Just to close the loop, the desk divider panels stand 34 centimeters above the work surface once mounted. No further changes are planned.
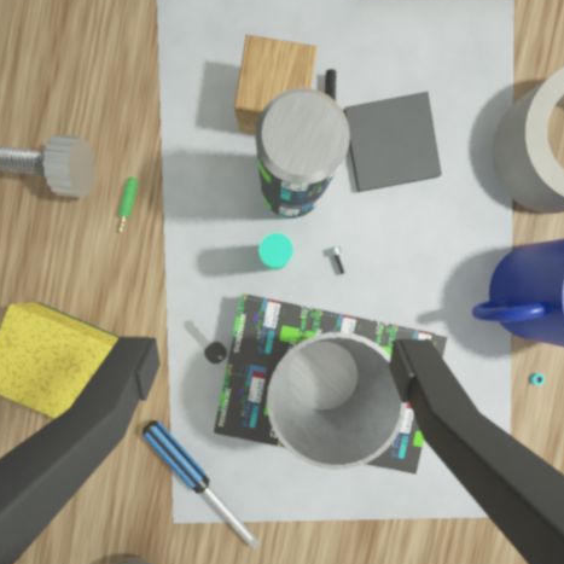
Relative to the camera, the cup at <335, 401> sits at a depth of 33.6 centimeters.
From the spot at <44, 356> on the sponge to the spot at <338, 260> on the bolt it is 25.3 centimeters.
